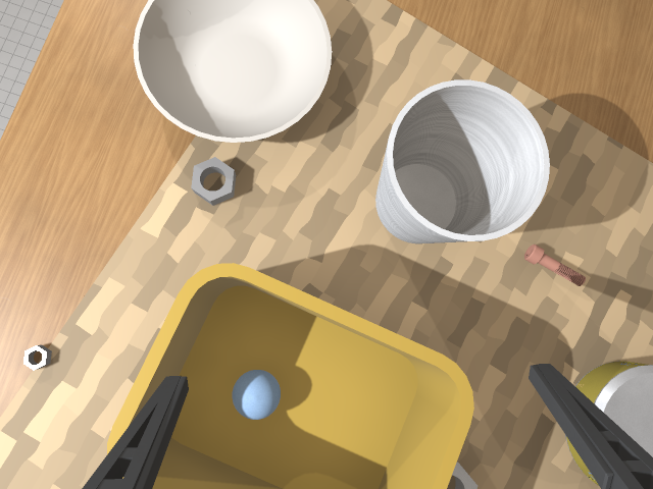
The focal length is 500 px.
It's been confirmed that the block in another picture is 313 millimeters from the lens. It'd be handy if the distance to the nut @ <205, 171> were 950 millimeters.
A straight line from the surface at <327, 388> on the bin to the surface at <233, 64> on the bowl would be 226 millimeters long.
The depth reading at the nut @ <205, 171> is 323 millimeters.
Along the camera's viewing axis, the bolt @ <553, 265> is 333 millimeters out.
